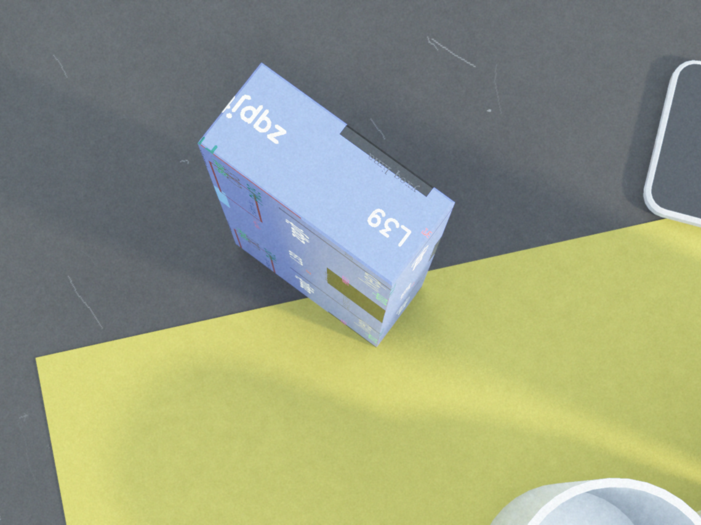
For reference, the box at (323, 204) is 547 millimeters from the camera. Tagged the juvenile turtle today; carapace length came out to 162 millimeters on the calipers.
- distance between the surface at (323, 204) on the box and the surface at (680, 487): 312 millimeters
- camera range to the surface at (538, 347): 757 millimeters
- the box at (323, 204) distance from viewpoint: 547 millimeters
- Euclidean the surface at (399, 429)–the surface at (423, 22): 237 millimeters
